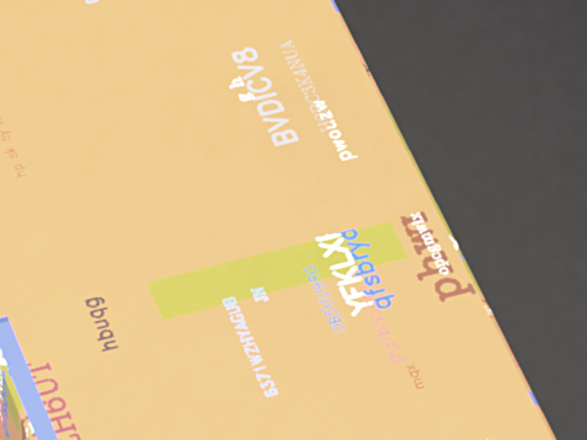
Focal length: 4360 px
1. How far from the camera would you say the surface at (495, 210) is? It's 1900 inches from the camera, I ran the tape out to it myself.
1900 inches can't be right. It looks like about 29.2 inches.
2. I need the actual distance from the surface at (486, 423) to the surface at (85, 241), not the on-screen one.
2.6 inches
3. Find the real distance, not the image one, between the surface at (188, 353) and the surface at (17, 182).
1.6 inches
